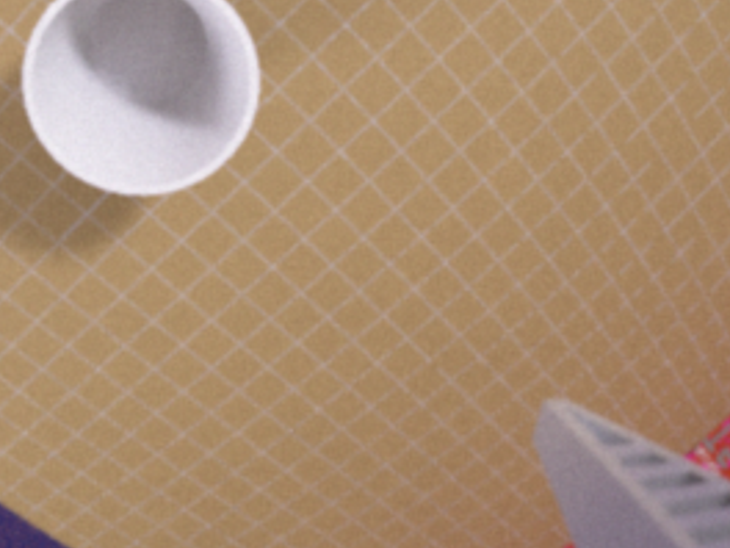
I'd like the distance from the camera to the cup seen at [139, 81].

34.8 cm

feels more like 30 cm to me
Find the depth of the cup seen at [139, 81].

34.8 cm

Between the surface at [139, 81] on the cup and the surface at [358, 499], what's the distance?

30.5 cm

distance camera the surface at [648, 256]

46.8 cm

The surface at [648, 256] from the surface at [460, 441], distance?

16.4 cm

